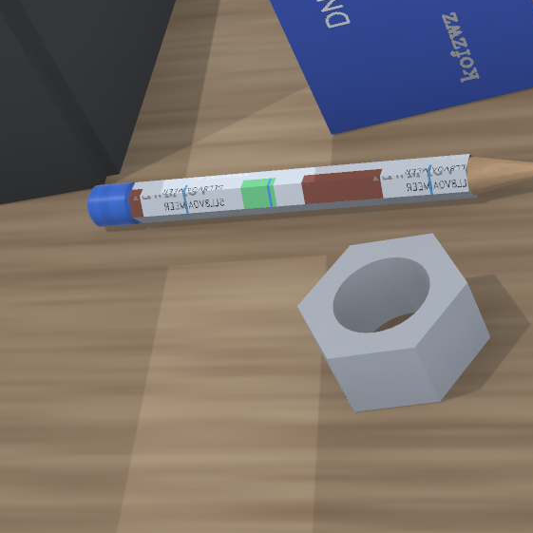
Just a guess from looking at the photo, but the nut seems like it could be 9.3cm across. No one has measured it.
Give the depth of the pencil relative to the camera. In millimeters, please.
410mm
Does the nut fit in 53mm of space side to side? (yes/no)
Yes
